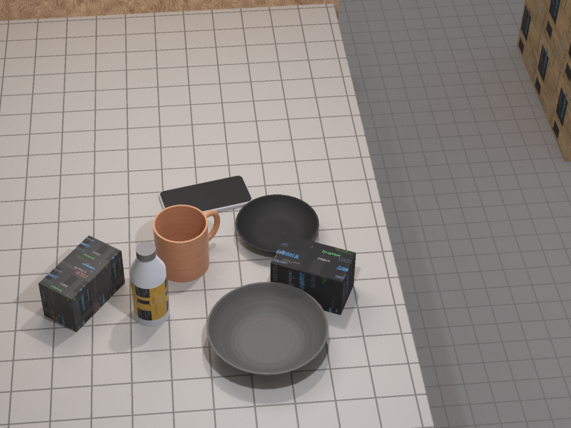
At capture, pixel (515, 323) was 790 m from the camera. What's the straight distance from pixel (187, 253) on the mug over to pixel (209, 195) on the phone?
0.21 m

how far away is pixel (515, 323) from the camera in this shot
I think there's been a mix-up: it looks like 2.95 m, not 790 m.

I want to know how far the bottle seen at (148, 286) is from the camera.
Its depth is about 1.83 m.

